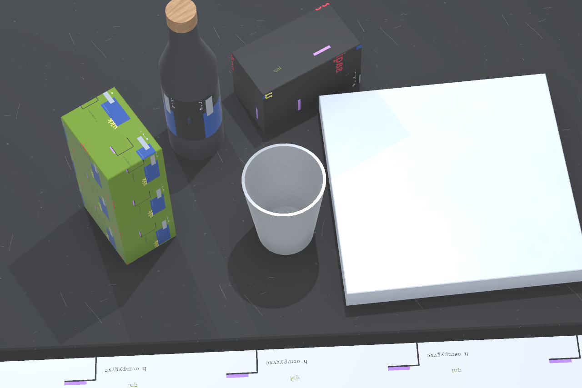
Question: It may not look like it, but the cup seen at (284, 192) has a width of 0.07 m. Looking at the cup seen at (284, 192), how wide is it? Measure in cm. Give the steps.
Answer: Physical span = 7.0 cm, as given
So the width is 7.0 cm.
